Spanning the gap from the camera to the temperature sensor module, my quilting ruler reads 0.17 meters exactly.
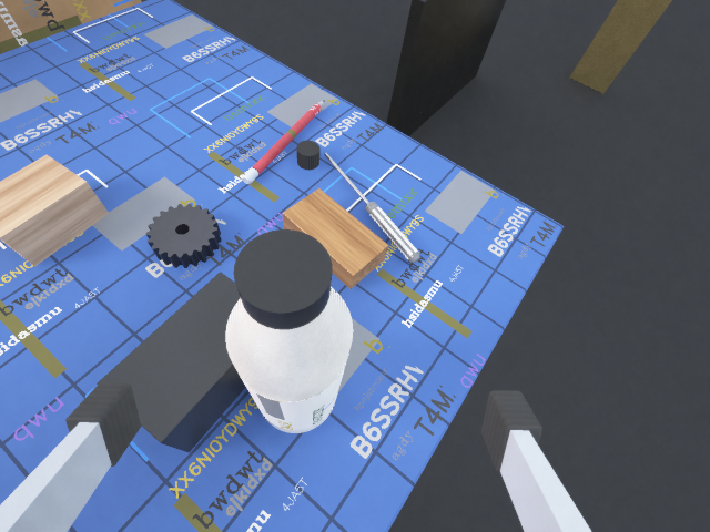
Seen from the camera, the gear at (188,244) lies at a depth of 0.29 meters.
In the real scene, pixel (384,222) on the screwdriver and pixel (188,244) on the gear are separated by 0.16 meters, point to point.
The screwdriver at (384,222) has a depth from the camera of 0.32 meters.
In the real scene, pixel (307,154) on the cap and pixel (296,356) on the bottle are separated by 0.26 meters, point to point.
